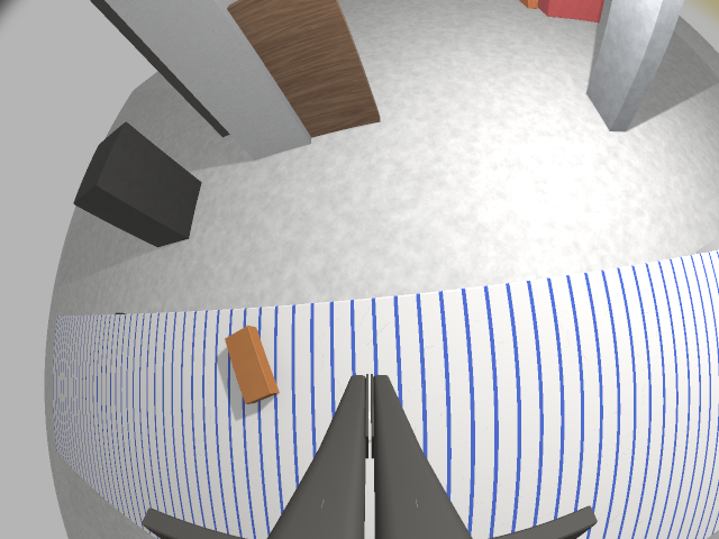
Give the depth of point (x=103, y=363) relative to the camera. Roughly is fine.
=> Estimated at 50 centimeters.
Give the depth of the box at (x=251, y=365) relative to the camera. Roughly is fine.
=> Its depth is about 37 centimeters.
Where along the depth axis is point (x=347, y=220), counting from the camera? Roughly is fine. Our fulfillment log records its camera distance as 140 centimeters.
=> 140 centimeters from the camera.
